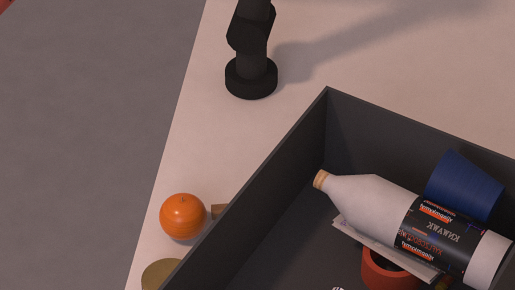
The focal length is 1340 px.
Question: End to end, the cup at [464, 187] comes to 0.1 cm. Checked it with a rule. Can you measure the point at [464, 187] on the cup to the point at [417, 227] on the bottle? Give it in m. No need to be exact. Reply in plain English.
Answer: Approximately 0.1 m.

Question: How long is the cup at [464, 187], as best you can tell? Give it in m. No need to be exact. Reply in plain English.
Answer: About 0.1 m, going by the photo. Is 0.1 cm a typo?

